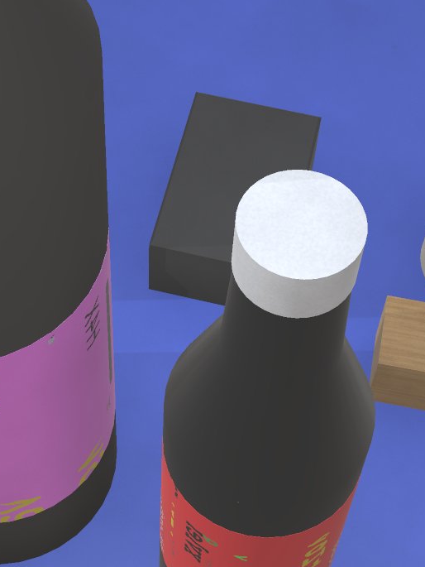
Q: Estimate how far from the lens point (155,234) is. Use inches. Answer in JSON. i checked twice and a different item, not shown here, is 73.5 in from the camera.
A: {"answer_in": 21.3}
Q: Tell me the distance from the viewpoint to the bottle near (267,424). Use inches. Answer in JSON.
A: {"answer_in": 13.9}
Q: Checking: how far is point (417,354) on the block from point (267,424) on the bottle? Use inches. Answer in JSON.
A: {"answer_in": 7.1}
